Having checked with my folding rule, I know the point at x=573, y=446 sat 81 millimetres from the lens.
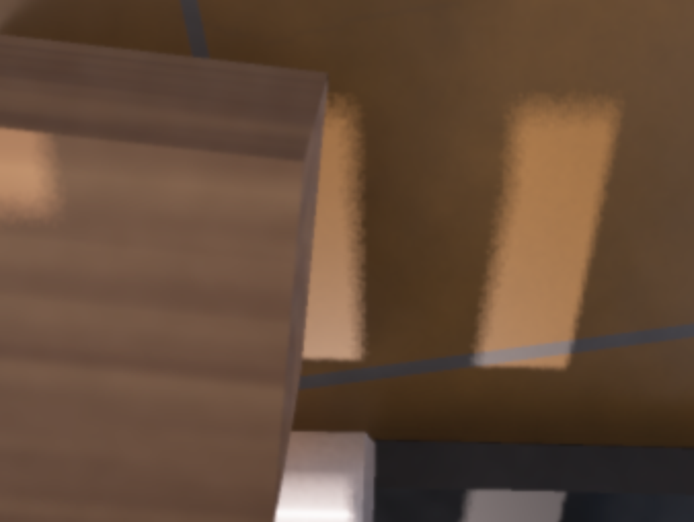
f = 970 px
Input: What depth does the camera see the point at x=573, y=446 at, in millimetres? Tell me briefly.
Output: Depth: 81 mm.
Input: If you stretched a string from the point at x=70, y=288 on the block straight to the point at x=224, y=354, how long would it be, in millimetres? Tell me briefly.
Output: Straight line: 9 mm.
